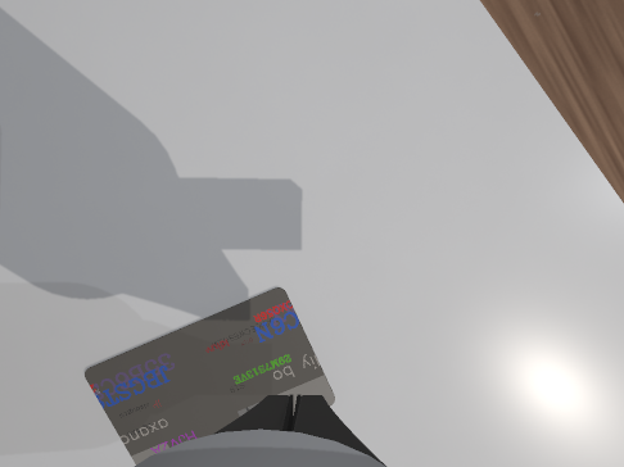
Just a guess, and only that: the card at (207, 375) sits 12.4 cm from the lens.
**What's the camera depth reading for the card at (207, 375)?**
16 cm.

